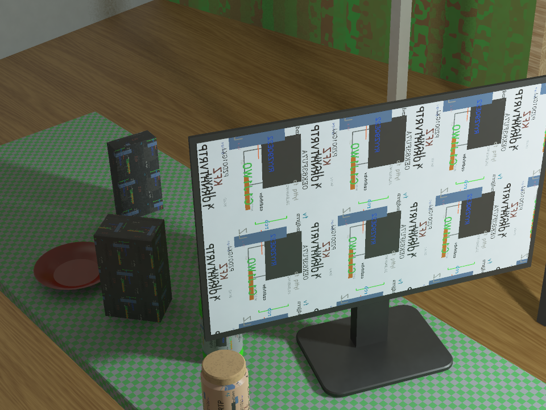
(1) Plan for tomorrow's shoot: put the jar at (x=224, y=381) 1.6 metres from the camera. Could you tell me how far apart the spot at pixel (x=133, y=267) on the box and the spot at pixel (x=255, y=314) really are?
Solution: roughly 0.26 metres
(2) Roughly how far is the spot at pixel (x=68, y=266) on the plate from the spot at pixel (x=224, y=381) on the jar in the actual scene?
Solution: roughly 0.57 metres
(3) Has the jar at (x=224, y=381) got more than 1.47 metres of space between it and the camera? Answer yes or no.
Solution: no
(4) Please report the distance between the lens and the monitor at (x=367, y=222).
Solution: roughly 1.38 metres
